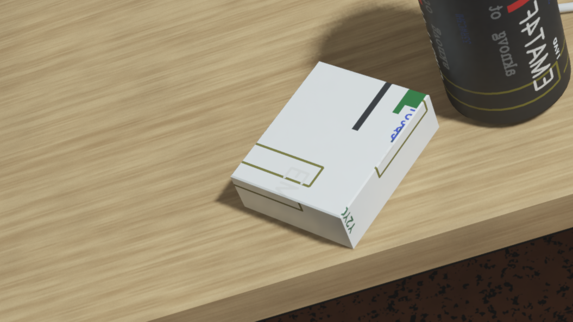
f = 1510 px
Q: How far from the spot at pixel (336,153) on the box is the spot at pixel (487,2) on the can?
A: around 4 inches
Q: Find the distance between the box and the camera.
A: around 30 inches
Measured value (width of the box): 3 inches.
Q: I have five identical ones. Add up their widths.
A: 15 inches
